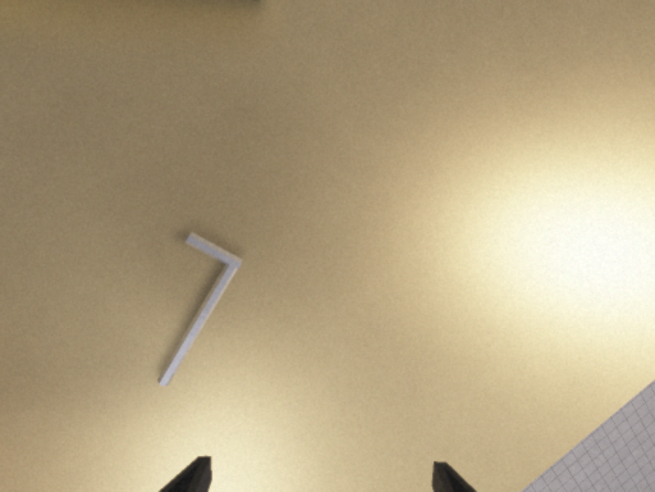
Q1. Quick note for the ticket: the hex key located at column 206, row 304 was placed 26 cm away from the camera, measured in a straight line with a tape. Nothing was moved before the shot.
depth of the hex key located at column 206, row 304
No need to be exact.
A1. 26 cm

